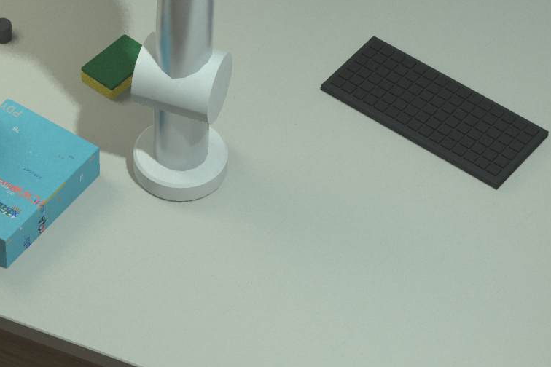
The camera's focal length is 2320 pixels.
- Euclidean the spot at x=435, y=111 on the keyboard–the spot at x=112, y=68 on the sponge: 0.5 metres
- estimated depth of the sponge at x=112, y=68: 3.3 metres
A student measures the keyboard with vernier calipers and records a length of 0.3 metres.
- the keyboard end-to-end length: 0.3 metres
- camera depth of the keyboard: 3.3 metres
